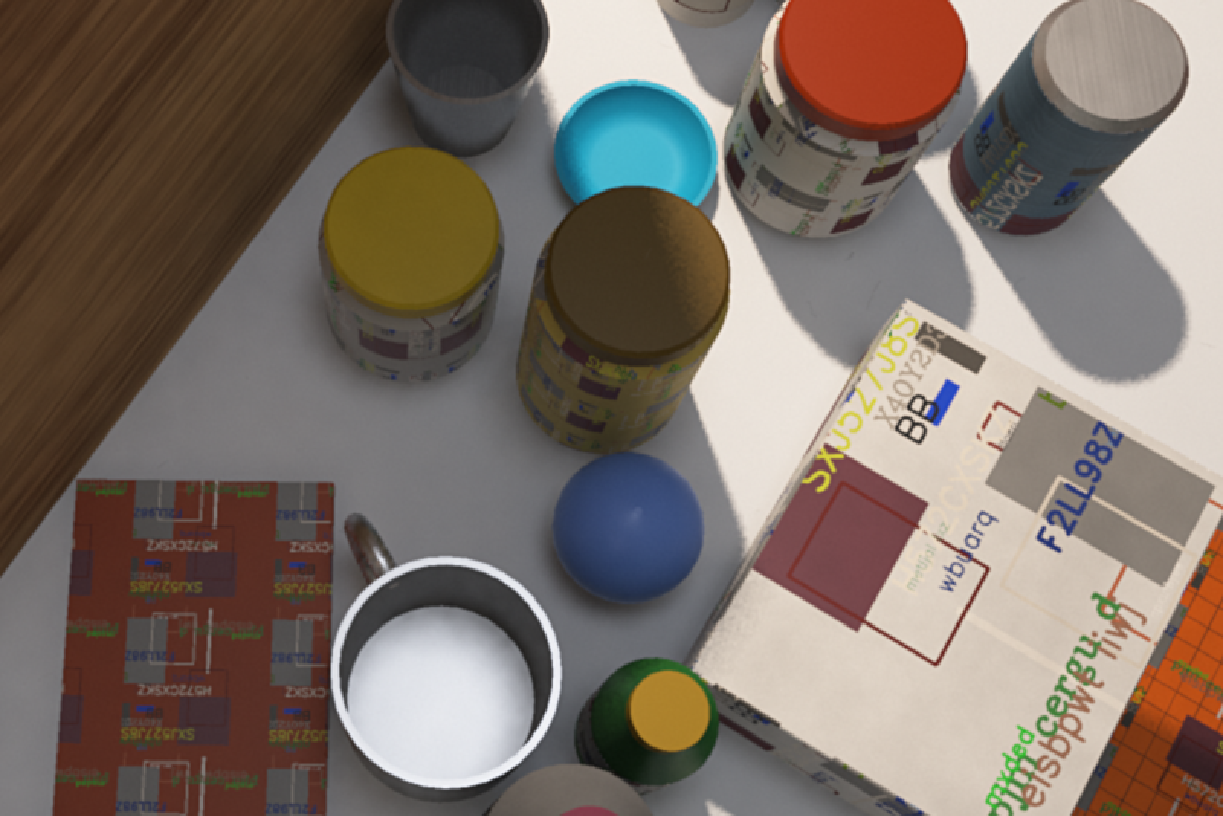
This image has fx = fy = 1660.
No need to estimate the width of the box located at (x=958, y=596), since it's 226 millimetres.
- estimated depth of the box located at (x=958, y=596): 966 millimetres
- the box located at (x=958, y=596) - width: 226 millimetres
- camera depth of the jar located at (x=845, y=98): 971 millimetres
